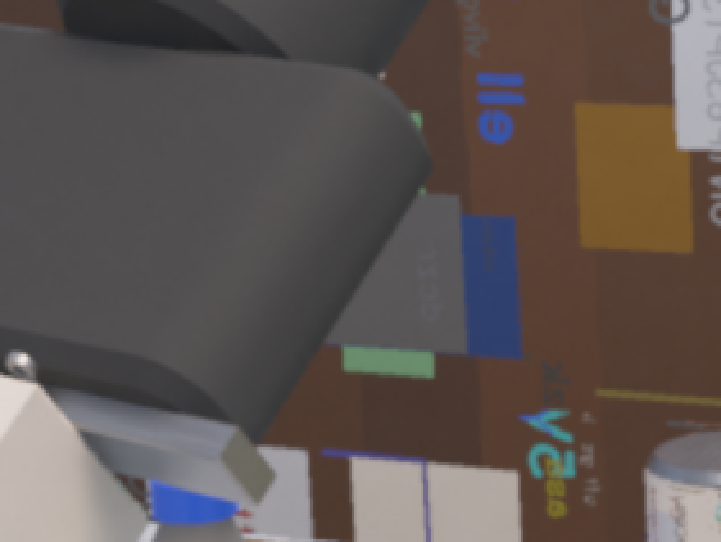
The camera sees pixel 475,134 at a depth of 1.88 m.
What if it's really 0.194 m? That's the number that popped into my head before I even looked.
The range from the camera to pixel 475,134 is 1.88 m.
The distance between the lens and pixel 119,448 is 0.491 m.
